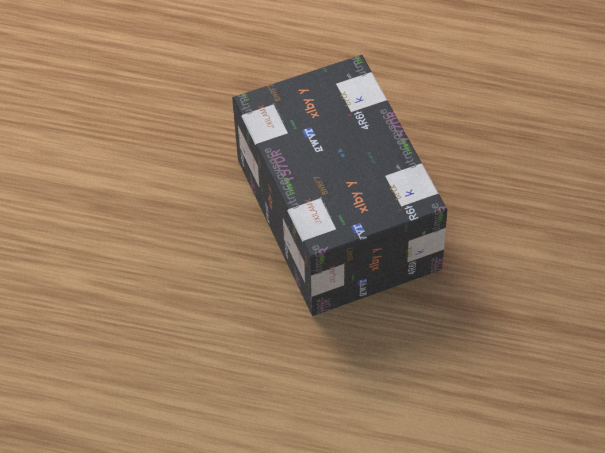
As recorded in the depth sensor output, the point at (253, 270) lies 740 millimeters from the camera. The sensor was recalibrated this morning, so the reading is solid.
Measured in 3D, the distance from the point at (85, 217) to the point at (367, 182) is 135 millimeters.
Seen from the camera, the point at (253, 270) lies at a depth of 740 millimeters.
